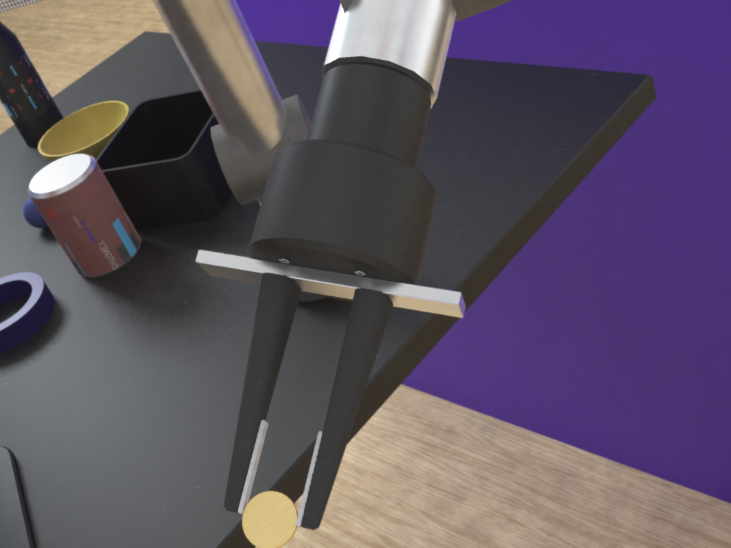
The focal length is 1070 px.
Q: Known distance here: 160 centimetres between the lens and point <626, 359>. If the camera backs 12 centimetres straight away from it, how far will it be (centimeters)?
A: That comes to 172 centimetres.
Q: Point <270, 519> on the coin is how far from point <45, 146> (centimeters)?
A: 98.3 centimetres
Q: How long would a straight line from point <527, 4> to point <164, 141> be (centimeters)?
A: 45.8 centimetres
